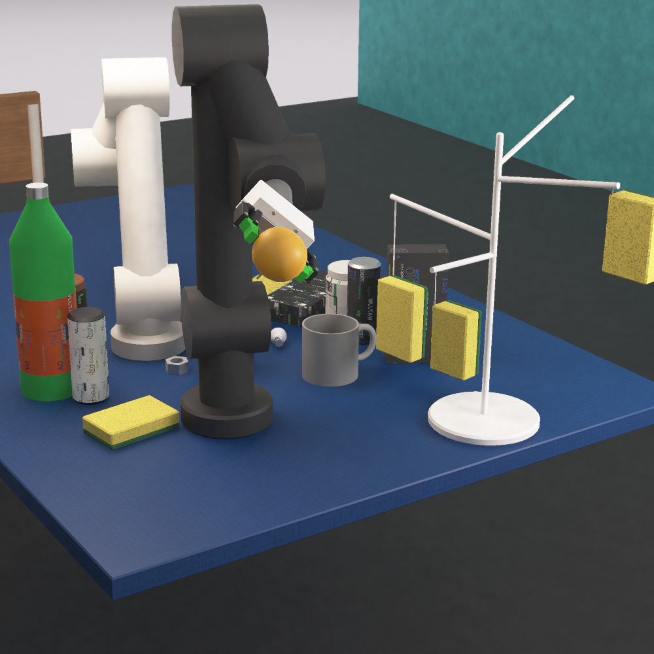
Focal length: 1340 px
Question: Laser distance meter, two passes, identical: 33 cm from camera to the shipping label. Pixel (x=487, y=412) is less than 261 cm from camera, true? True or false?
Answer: true

